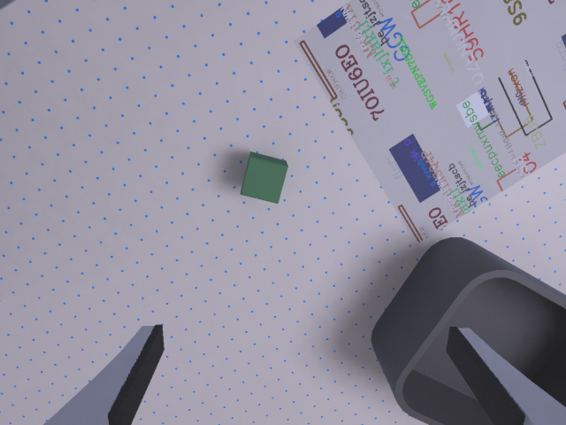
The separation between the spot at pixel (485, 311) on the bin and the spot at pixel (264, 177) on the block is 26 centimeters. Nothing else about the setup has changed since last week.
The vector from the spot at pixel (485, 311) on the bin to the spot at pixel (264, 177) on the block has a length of 26 centimeters.
